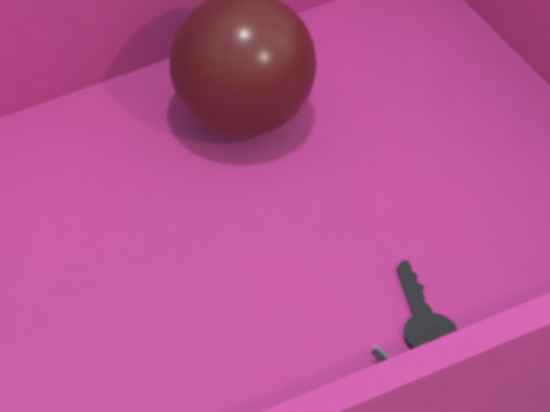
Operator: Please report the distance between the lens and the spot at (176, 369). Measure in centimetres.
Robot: Depth: 87.8 cm.
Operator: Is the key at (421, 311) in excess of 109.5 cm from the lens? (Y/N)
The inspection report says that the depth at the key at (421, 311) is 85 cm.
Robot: N.
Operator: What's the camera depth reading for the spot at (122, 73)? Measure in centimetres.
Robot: The depth is 93.8 cm.
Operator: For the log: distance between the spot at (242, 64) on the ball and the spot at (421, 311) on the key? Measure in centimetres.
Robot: I get 10.9 cm.
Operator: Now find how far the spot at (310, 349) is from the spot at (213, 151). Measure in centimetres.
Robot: It comes to 10.4 cm.
